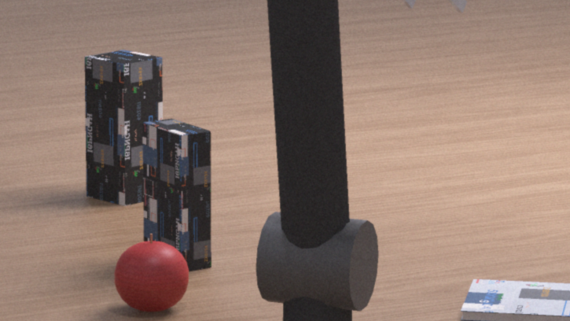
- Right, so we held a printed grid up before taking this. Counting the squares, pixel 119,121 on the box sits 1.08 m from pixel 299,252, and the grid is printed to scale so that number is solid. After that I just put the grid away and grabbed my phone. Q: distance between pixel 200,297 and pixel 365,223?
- about 0.53 m
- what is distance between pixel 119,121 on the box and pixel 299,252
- 1.08 m
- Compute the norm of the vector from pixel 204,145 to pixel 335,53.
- about 0.72 m
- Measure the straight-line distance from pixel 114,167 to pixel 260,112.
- about 0.81 m
